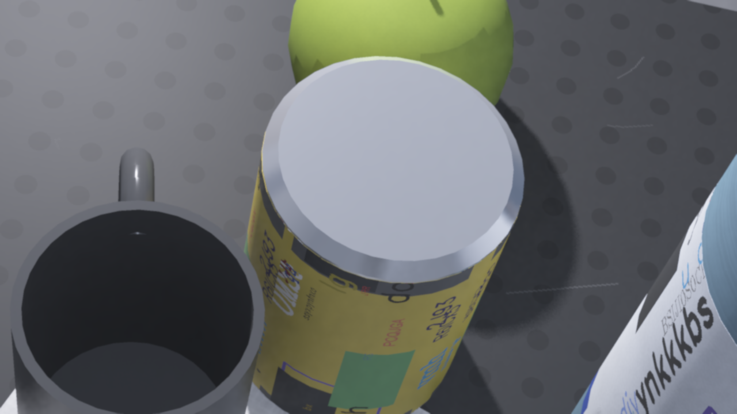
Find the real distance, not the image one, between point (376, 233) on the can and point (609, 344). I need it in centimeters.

~15 cm

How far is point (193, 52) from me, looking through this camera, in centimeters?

~59.5 cm

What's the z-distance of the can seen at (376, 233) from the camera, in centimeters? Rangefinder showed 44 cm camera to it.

44 cm

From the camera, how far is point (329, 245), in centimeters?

~43.7 cm

